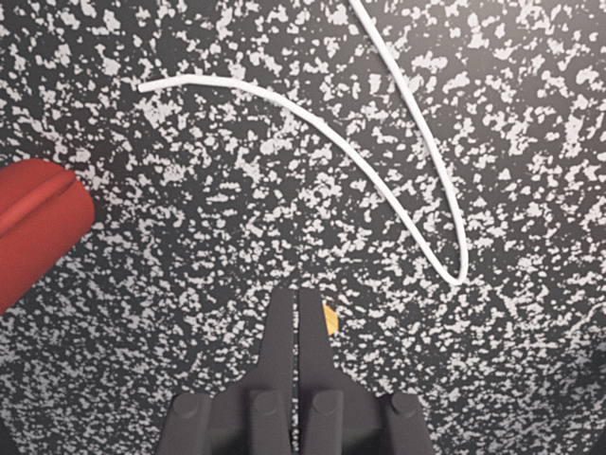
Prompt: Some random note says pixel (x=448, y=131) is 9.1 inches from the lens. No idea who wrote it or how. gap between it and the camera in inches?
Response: Approx. 11.4 inches

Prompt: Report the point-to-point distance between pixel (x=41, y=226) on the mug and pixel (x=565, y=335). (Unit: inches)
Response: Approx. 18.1 inches

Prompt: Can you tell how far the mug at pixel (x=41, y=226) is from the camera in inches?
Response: Approx. 10.7 inches

